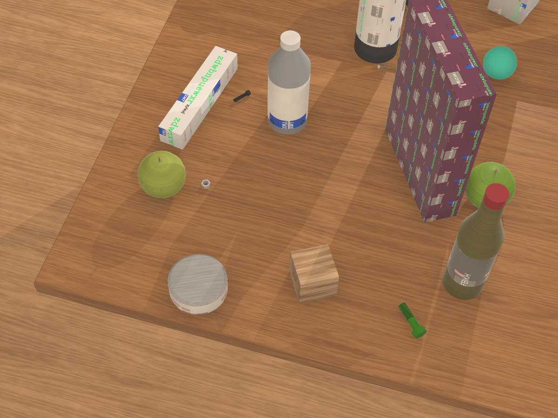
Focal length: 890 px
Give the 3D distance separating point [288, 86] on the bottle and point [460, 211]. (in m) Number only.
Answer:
0.33
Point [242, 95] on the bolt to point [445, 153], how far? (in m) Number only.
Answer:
0.41
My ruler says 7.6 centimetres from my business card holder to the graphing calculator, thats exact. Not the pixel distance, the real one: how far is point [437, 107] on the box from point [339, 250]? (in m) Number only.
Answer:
0.27
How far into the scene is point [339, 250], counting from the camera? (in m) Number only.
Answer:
1.34
